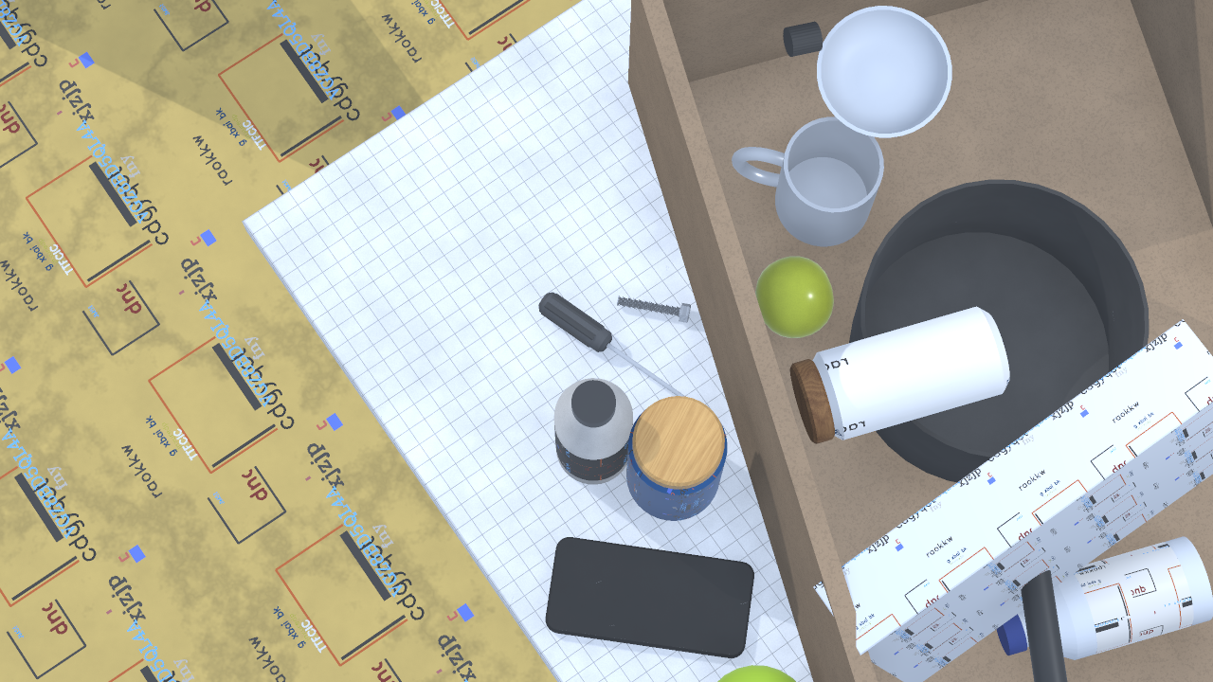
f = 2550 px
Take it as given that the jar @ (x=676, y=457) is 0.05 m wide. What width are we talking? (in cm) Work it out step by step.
Real size ≈ 5.0 cm (your figure)
No estimate is needed, so the answer is 5.0 cm.
